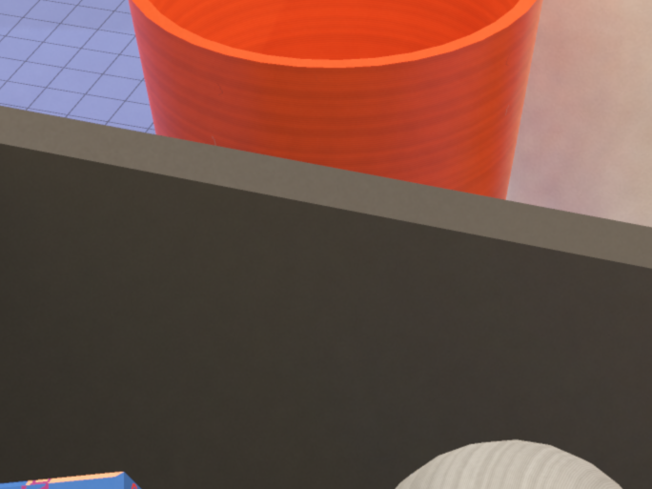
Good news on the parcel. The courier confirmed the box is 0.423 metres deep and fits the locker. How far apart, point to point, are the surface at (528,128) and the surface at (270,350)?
~0.185 metres
